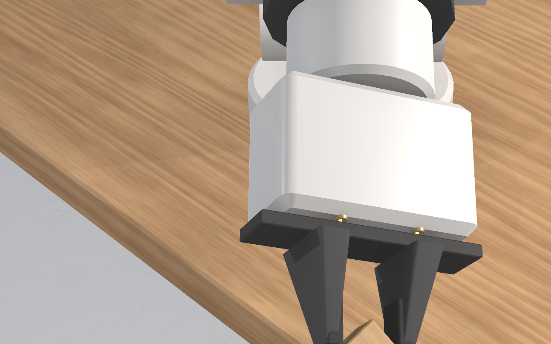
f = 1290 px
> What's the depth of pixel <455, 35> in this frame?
1011 millimeters
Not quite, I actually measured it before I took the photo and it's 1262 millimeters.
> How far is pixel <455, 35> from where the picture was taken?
1262 millimeters
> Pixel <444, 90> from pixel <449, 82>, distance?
16 millimeters
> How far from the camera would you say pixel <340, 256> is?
622 millimeters
